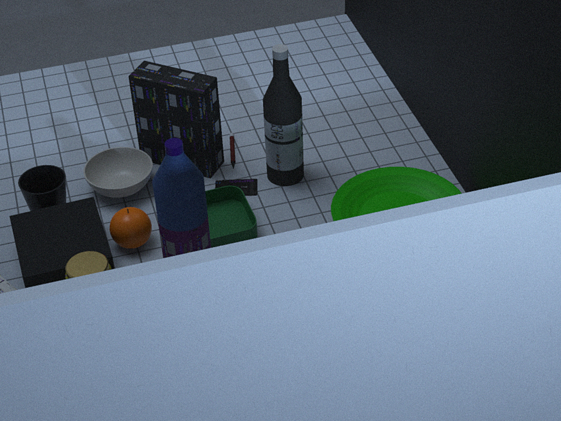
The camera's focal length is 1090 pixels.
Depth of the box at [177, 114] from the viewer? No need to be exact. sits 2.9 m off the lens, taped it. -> 2.9 m from the camera.
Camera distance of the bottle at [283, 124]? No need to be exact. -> 2.83 m from the camera.
